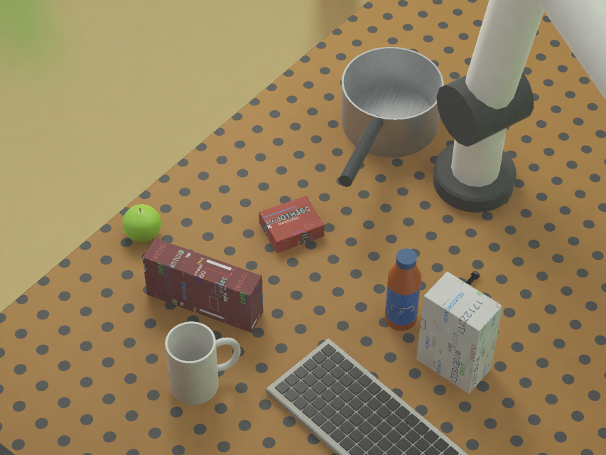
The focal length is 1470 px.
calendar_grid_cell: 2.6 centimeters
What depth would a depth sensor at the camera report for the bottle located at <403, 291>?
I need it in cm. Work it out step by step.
True span ≈ 4.7 cm
Edge pixels: (387, 288), (419, 290)
Apparent span = sqrt((419 - 387)^2 + (290 - 288)^2) = 32 px
Depth = focal length * true span / apparent span = 1470 * 4.7 / 32 = 215.9 cm
